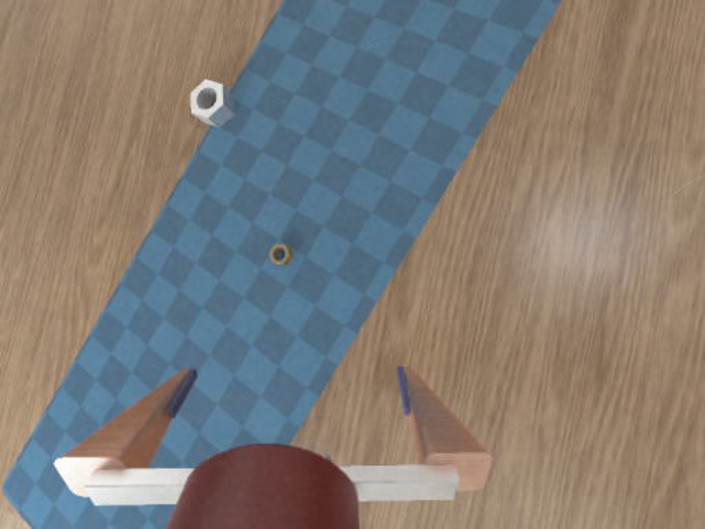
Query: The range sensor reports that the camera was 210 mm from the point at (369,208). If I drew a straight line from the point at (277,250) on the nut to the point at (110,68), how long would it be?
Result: 229 mm
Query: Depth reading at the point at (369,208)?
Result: That's given as 210 mm.
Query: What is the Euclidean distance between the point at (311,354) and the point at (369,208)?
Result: Straight line: 102 mm.
